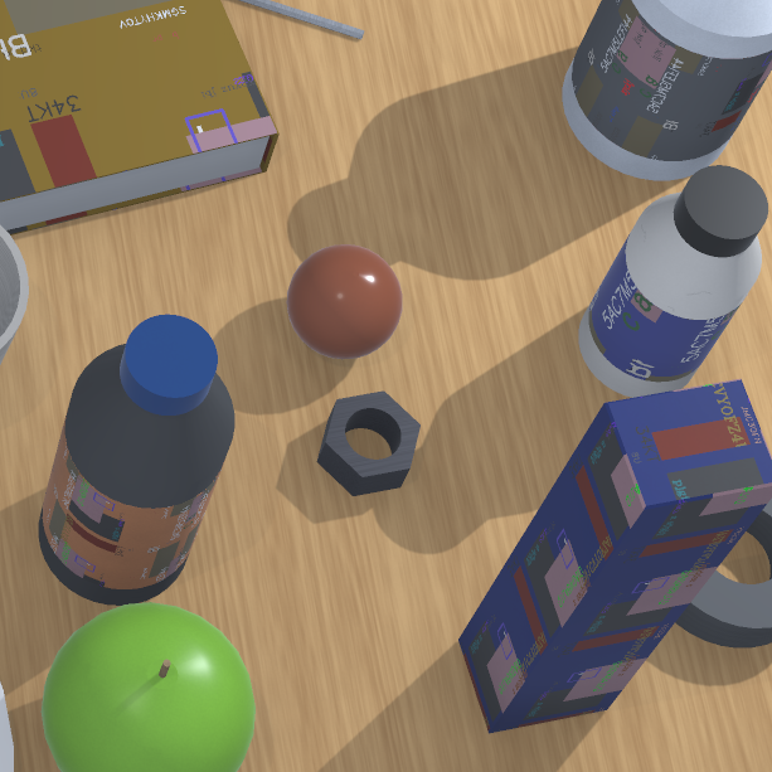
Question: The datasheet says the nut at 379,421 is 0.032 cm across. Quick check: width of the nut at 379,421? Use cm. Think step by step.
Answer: 0.032 cm can't be right, so I'll go by the picture.
Depth: about 107.3 cm
Edges: (325, 432), (412, 454)
Size in pixels = sqrt((412 - 325)^2 + (454 - 432)^2) = 90 px
Focal length: about 2950 px
Actual size = depth * size in pixels / focal length = 107.3 * 90 / 2950 = 3.3 cm
